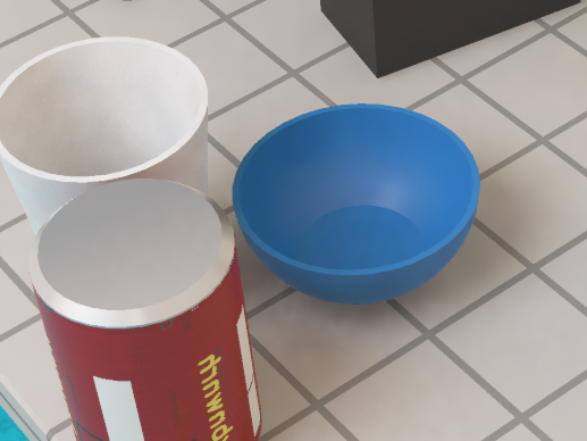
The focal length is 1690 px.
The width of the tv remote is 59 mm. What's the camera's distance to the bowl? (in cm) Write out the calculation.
Physical size ≈ 10.2 cm
Endpoints: (233, 204), (477, 204)
Size in the image = 477 - 233 = 244 px
Depth = focal length · physical size / size in the image = 1690 · 10.2 / 244 = 70.6 cm
